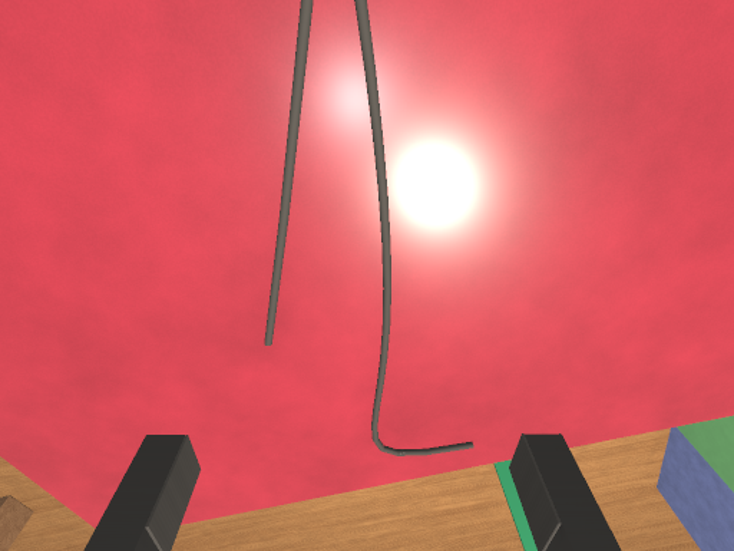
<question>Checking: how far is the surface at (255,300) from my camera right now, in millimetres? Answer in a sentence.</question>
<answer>It's 182 mm away.</answer>
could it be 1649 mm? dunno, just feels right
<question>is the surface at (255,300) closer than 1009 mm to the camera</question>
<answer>Yes</answer>
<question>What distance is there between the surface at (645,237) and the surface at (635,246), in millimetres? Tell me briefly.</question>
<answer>Straight line: 5 mm.</answer>
